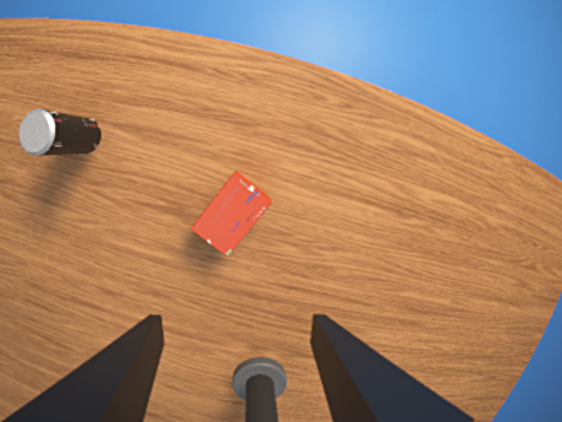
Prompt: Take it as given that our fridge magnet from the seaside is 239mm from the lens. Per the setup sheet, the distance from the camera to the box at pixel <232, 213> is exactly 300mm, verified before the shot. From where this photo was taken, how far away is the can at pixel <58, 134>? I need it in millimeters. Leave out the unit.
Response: 224

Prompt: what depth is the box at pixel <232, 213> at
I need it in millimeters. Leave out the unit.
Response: 300

